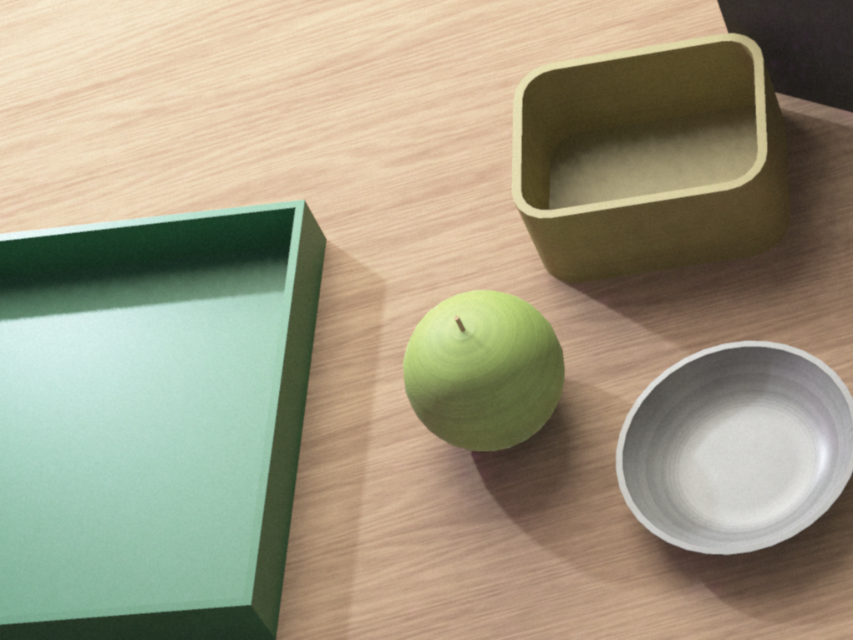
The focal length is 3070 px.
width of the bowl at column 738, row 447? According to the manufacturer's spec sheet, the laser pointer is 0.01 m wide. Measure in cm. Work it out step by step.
Depth ≈ 140.5 cm
Endpoints: (624, 498), (850, 396)
Size in the image = √((850 - 624)² + (498 - 396)²) = 248 px
Actual size = depth × size in the image / focal length = 140.5 × 248 / 3070 = 11.3 cm
